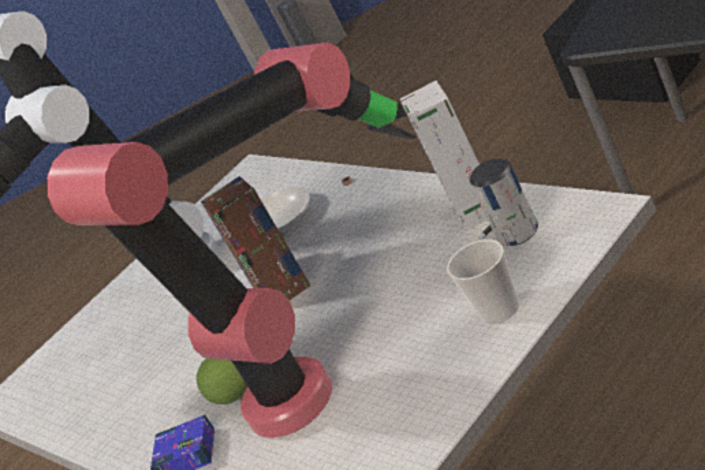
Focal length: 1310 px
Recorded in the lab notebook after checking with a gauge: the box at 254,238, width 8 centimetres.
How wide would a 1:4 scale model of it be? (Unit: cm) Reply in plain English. Going by the figure you gave, it's 2 centimetres.
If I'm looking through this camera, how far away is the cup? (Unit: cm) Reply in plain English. 183 centimetres from the camera.
